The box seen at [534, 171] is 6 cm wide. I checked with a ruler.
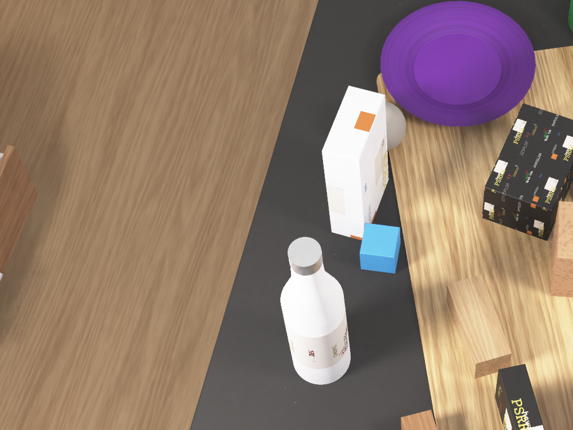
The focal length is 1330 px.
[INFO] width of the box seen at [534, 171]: 6 cm.
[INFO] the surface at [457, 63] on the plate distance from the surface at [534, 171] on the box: 15 cm.
